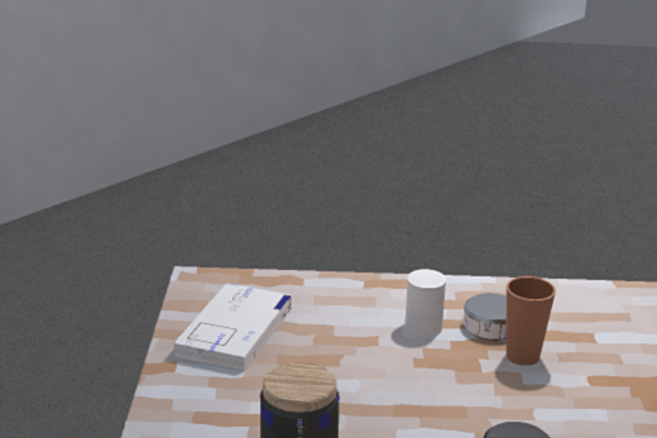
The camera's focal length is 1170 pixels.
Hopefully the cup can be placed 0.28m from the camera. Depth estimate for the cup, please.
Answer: 1.58m
